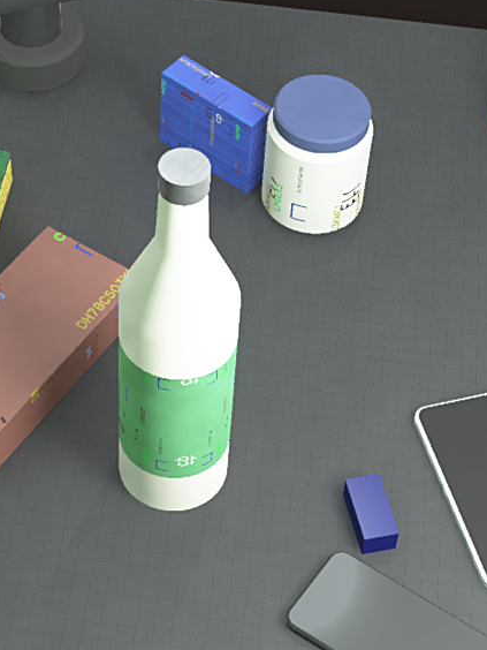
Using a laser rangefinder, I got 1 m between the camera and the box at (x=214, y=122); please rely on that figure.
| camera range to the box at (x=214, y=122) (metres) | 1 |
